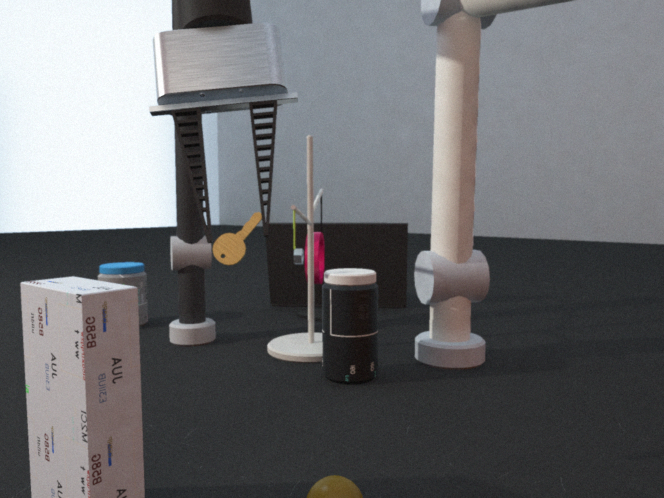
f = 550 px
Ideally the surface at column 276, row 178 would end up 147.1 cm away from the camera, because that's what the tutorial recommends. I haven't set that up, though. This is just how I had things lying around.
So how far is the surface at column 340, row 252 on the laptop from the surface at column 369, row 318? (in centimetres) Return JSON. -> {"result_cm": 49.6}
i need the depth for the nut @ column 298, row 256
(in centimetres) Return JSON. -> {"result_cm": 71}
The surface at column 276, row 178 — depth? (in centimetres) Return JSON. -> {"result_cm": 528}
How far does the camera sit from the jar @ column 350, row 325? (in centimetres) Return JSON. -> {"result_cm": 71}
